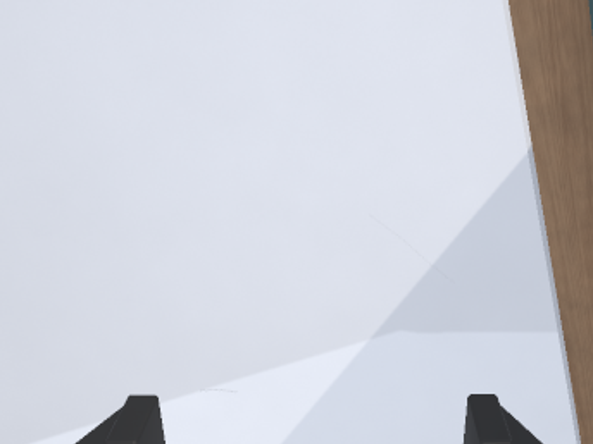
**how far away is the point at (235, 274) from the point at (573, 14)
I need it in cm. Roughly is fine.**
roughly 97 centimetres

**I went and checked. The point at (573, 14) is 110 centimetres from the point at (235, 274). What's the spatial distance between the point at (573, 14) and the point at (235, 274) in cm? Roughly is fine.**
110 centimetres, as you mentioned.

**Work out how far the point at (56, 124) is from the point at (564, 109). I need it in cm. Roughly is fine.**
114 centimetres

